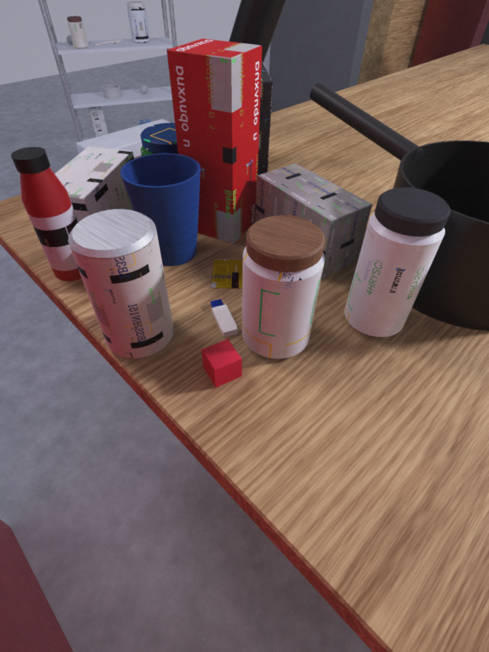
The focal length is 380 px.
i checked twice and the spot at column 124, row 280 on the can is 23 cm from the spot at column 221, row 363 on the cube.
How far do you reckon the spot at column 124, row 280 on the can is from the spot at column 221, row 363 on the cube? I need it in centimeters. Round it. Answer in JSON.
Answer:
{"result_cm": 23}
